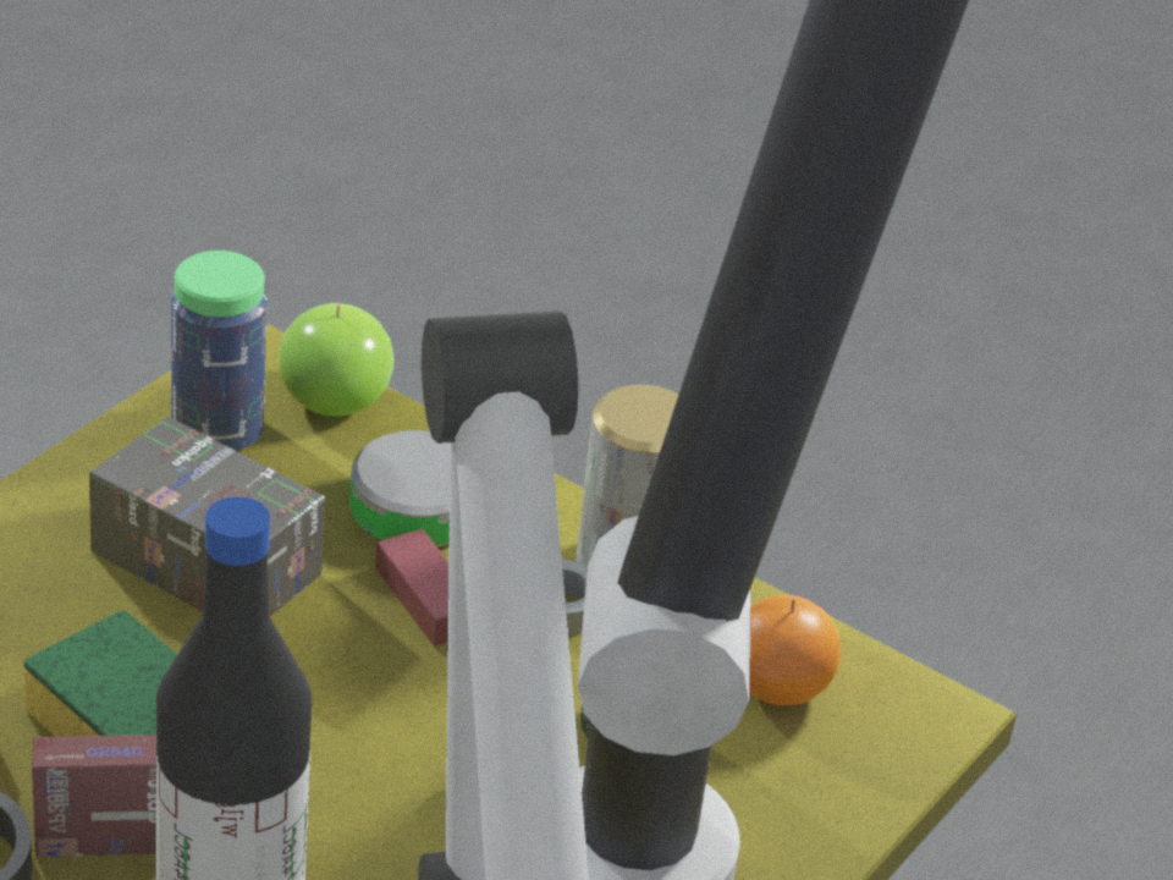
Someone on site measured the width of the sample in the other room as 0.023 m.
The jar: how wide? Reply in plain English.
I'd put it at 0.06 m.
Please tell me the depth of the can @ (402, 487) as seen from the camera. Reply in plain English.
Around 1.75 m.
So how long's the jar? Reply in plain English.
Maybe 0.12 m.
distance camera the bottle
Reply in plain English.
That's 1.33 m.
